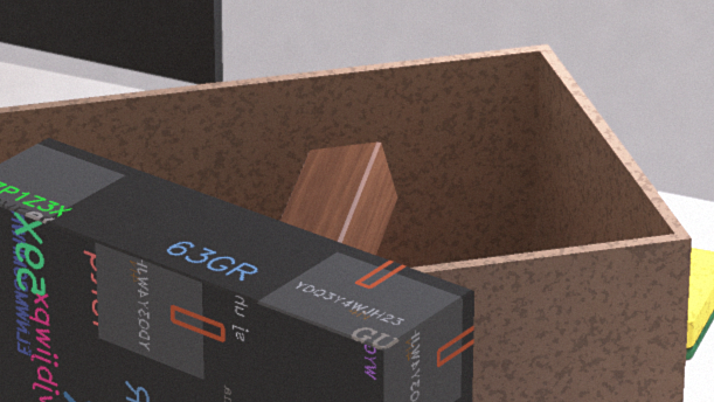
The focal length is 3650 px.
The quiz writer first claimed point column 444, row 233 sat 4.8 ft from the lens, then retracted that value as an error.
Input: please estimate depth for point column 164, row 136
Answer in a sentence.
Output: Point column 164, row 136 sits about 5.5 ft away.
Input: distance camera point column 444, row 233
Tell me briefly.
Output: Somewhere near 5.7 ft.
